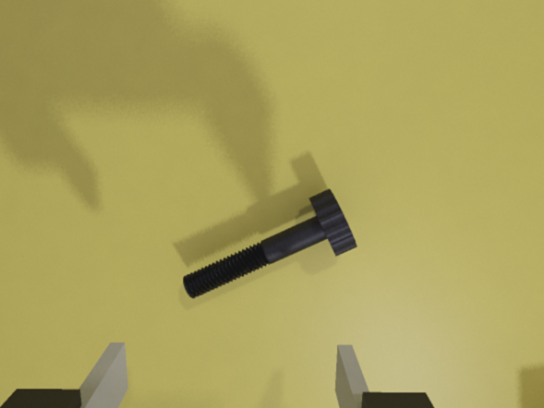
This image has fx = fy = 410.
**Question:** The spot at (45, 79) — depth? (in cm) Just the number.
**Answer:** 15.4

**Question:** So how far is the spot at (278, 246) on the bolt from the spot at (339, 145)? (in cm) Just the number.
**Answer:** 4.6

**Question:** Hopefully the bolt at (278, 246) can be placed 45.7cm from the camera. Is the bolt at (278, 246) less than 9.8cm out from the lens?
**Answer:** no

